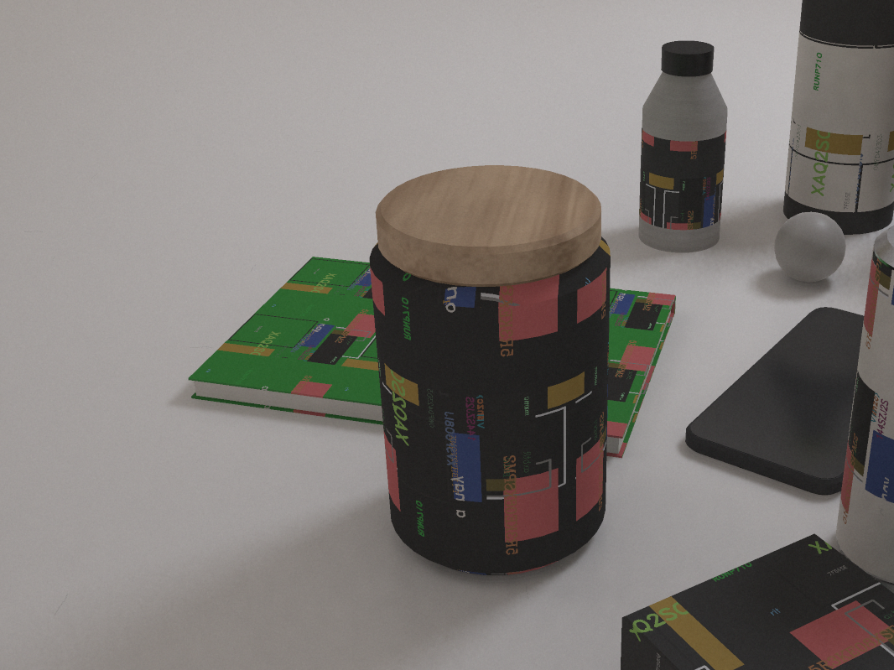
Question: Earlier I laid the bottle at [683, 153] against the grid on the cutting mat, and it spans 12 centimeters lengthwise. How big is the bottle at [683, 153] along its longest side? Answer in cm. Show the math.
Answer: Actual span = 12.0 cm (as stated)
No estimate is needed, so the answer is 12.0 cm.
